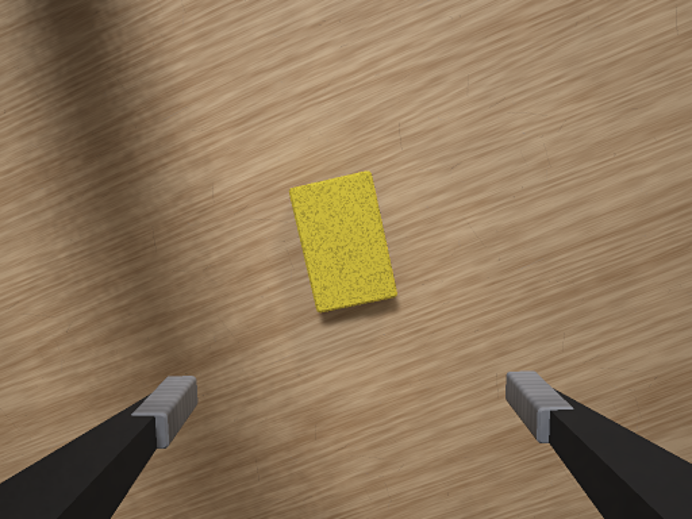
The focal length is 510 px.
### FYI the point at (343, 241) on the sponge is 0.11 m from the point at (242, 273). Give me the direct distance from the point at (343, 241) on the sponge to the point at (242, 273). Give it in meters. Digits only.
0.11

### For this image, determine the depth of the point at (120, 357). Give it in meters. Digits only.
0.504

